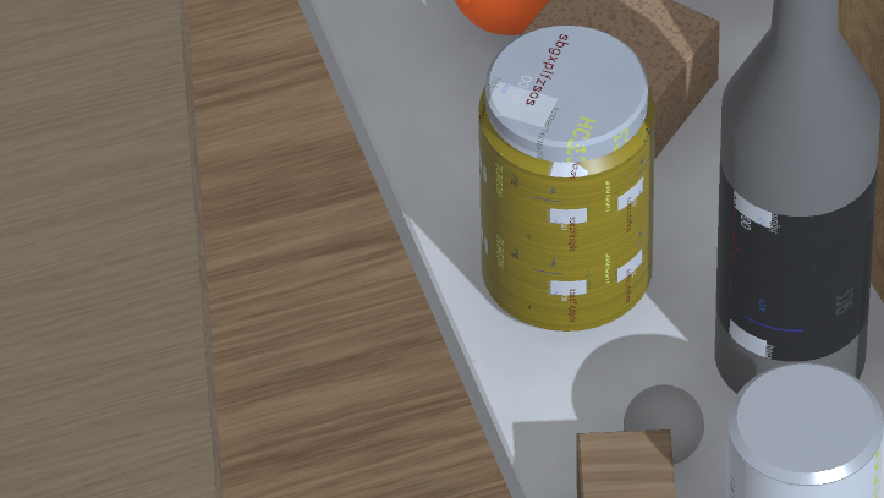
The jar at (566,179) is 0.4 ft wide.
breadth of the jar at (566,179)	0.4 ft
